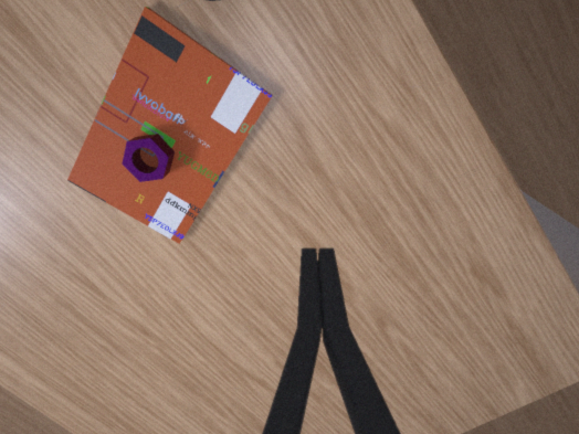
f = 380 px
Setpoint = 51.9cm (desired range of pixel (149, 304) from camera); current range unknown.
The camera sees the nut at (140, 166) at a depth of 36.8cm.
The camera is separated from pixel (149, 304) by 45.8cm.
